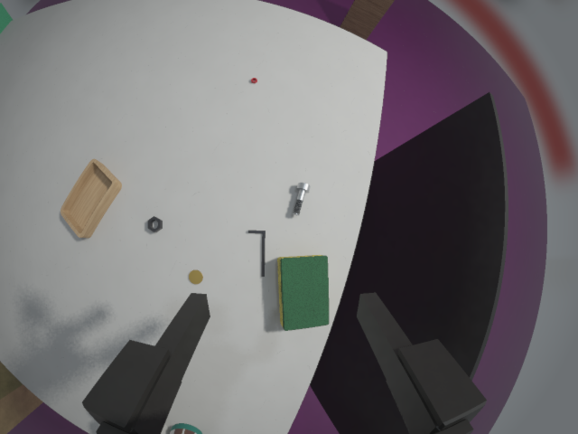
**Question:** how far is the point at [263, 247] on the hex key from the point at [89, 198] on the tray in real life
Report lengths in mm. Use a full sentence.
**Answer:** The point at [89, 198] on the tray and the point at [263, 247] on the hex key are 287 millimeters apart.

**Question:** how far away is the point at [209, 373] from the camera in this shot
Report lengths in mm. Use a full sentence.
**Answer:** Seen from the camera, the point at [209, 373] lies at a depth of 272 millimeters.

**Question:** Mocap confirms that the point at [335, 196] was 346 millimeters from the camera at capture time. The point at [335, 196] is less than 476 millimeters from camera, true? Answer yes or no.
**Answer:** yes

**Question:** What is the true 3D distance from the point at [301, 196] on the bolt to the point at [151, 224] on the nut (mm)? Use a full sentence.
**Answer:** The distance from the point at [301, 196] on the bolt to the point at [151, 224] on the nut is 217 millimeters.

